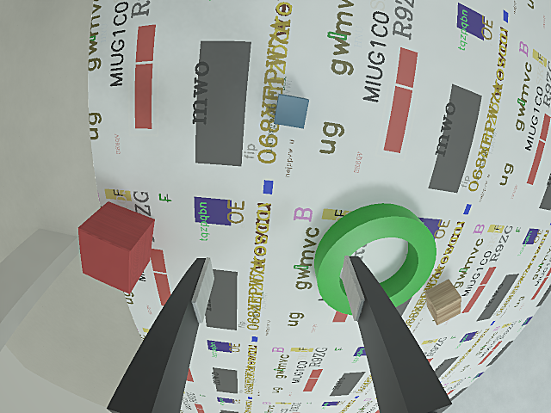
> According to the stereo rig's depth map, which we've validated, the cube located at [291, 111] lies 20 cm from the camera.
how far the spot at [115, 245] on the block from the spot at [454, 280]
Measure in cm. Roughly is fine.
43 cm.
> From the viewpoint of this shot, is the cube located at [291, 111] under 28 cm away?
Yes.
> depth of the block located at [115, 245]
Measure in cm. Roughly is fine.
21 cm.
